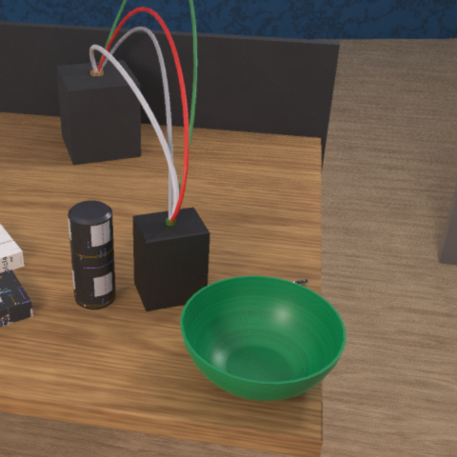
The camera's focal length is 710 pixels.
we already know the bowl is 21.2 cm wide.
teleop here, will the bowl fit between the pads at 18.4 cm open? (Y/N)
N.
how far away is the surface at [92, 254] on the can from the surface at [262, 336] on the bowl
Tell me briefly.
Straight line: 27.3 cm.
